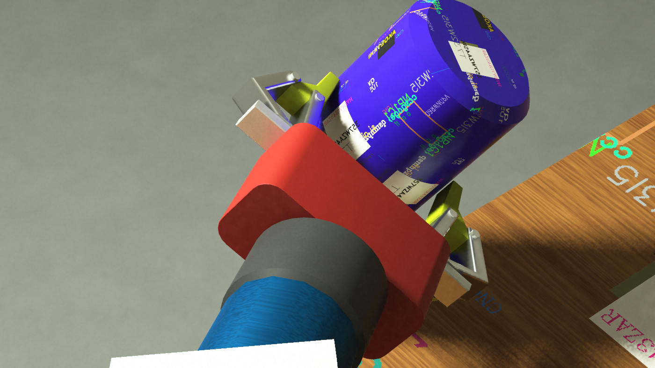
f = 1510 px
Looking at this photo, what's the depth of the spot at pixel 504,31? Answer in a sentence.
That's 195 cm.
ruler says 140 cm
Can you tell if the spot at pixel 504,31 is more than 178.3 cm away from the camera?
No.
